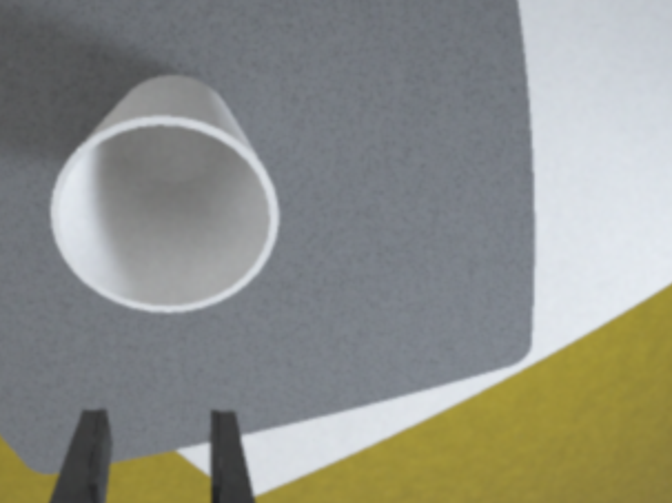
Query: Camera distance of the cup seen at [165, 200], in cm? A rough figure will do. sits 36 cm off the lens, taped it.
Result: 36
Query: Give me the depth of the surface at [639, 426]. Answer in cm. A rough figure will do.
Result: 242
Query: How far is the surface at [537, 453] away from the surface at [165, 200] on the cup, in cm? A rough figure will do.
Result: 238
